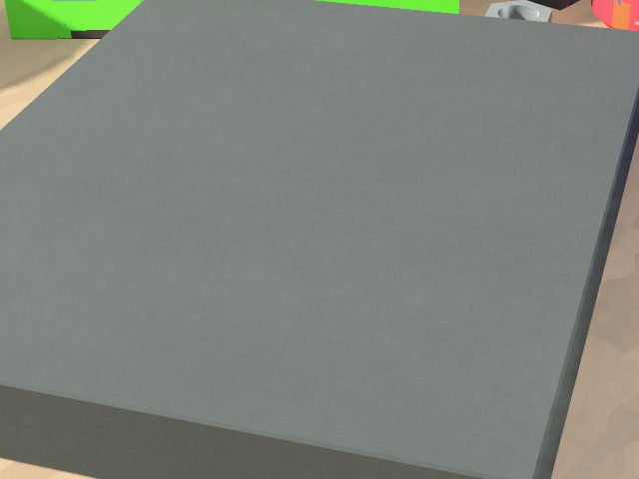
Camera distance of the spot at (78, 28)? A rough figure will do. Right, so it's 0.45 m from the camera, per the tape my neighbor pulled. 0.45 m
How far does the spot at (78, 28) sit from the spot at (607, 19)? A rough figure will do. ~0.18 m
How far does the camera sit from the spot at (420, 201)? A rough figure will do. ~0.31 m
